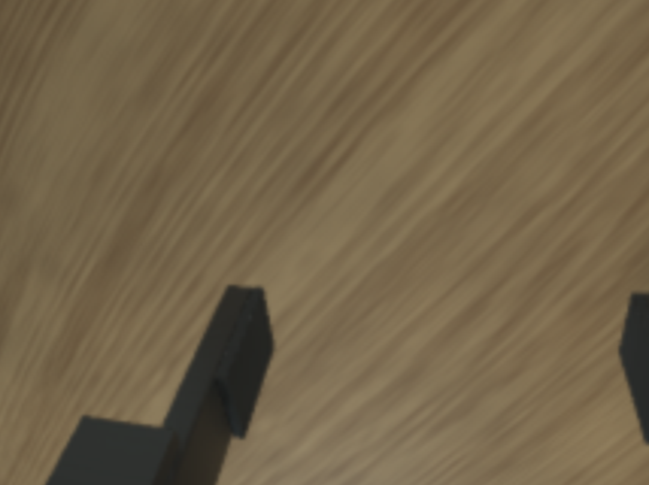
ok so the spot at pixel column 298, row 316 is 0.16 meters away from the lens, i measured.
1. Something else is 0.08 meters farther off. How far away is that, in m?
0.24 meters
